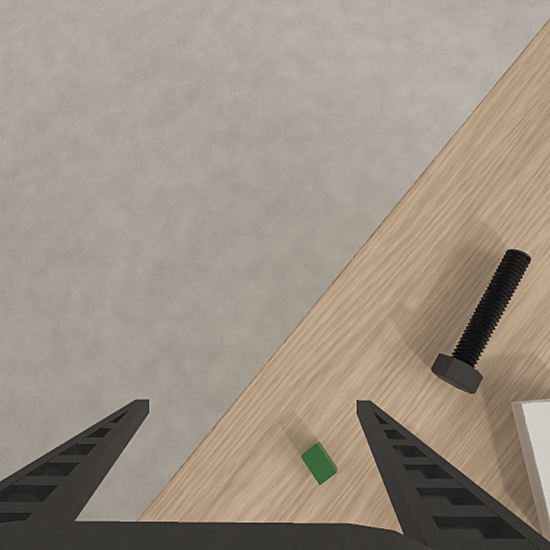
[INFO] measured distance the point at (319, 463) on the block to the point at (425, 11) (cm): 123.2
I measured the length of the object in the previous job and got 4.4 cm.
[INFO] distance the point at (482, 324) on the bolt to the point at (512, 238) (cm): 8.8
